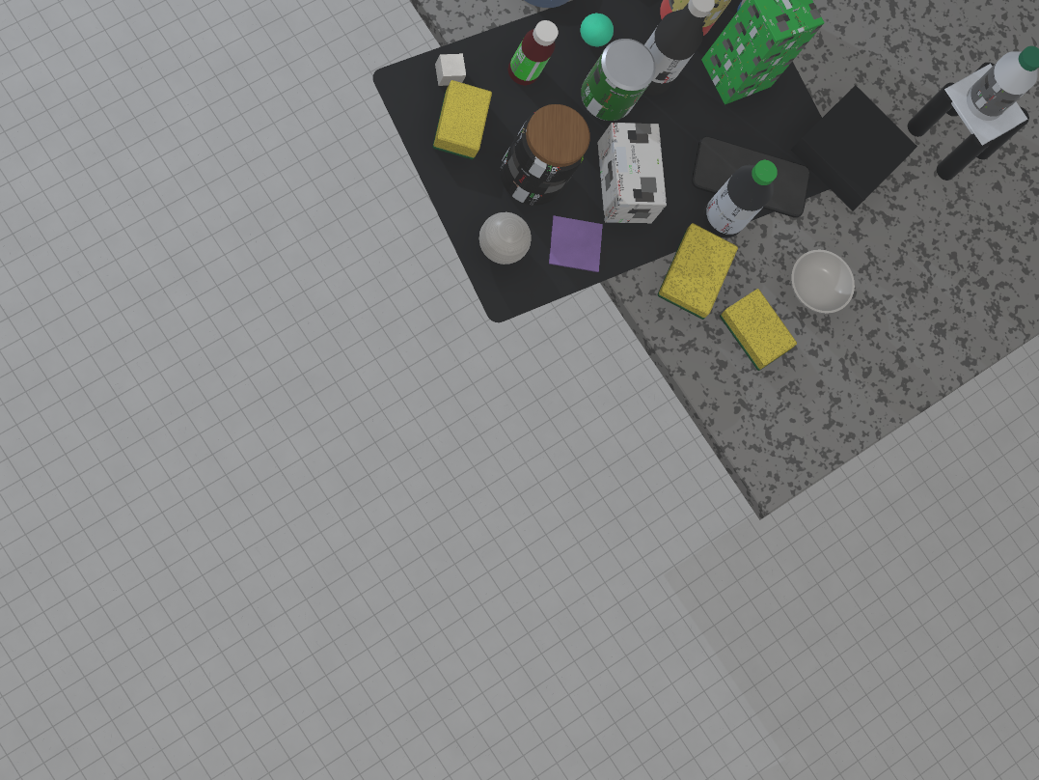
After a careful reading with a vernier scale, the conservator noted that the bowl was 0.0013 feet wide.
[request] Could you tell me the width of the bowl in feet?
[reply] That 0.0013 feet doesn't fit this picture. I'd estimate 0.3 feet.
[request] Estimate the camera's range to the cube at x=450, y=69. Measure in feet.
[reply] That's 10.2 feet.
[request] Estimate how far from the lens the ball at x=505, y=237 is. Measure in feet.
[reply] The camera is 9.9 feet from the ball at x=505, y=237.
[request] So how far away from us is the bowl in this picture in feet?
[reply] Around 10.4 feet.
